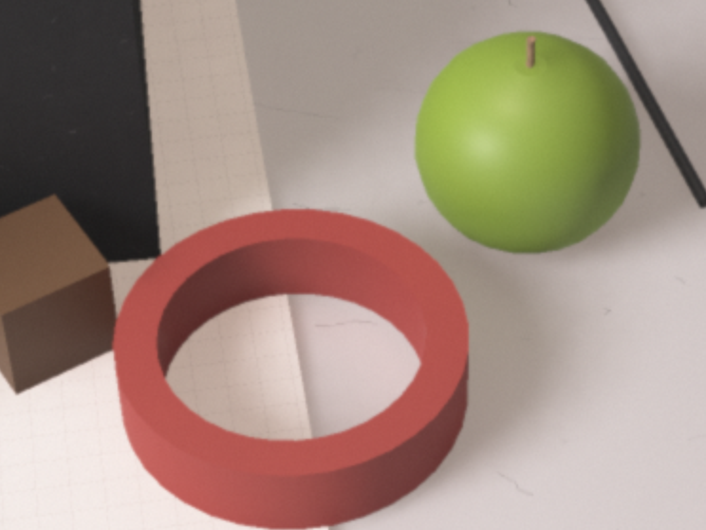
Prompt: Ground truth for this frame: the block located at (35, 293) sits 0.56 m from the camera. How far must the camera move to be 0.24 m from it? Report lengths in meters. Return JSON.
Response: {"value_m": 0.32}

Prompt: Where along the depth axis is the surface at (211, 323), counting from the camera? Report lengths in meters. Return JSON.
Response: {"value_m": 0.59}

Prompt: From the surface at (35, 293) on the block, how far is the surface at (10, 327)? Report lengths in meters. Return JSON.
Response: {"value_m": 0.01}

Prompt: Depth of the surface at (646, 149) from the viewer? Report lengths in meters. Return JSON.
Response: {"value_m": 0.631}

